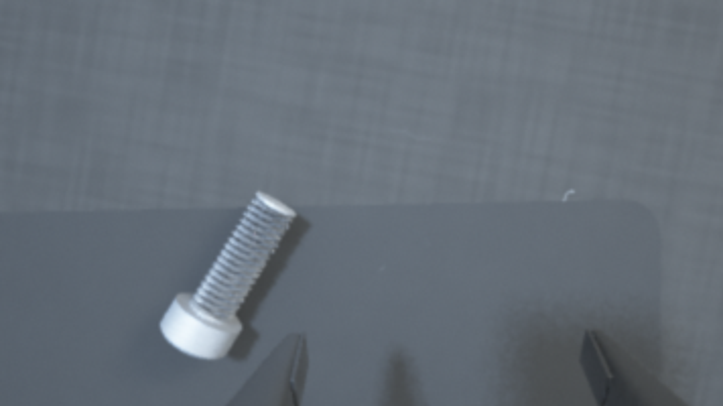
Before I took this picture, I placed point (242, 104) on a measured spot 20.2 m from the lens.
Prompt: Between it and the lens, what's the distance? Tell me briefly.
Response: 20.2 m can't be right. It looks like about 20.2 cm.

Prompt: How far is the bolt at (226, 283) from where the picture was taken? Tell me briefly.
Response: Roughly 18.3 cm.

